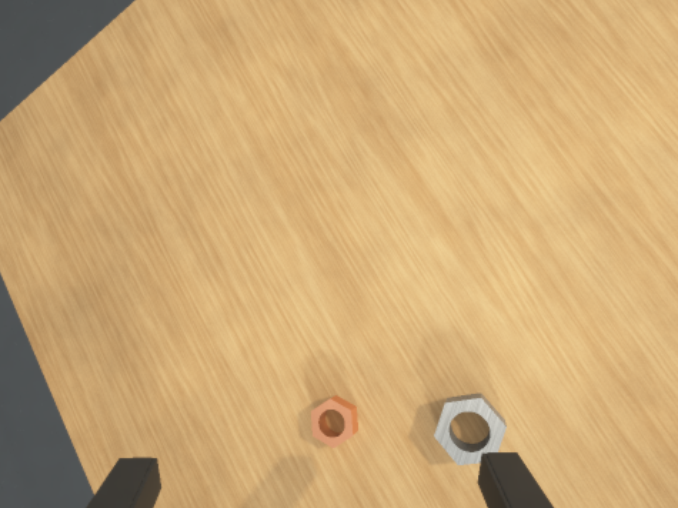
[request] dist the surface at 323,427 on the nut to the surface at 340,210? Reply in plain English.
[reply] They're about 103 mm apart.
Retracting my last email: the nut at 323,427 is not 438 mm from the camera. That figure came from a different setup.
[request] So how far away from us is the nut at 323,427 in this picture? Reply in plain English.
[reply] 219 mm or so.
